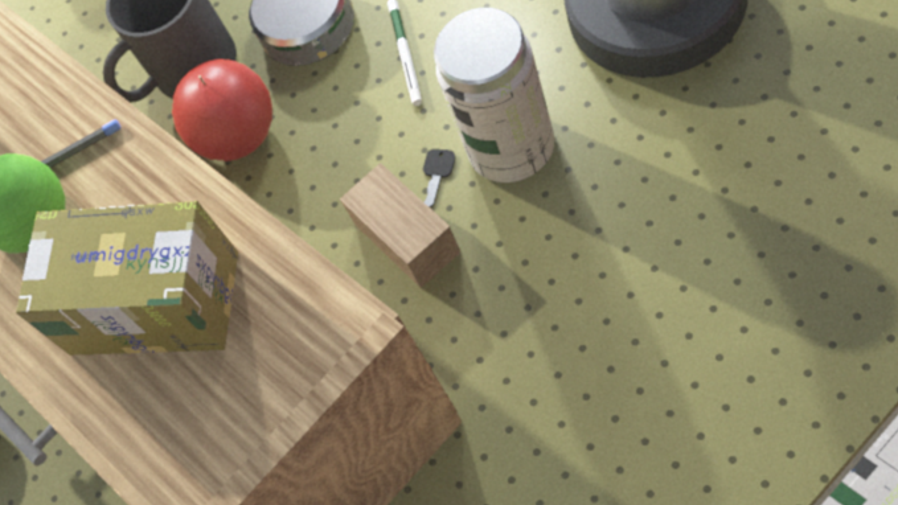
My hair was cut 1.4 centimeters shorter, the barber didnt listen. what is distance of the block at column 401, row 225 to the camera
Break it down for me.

Physical size ≈ 9.0 cm
Edges: (359, 183), (444, 267)
Apparent size = √((444 - 359)² + (267 - 183)²) = 120 px
Focal length ≈ 1240 px
Depth = focal length · physical size / apparent size = 1240 · 9.0 / 120 = 93.0 cm
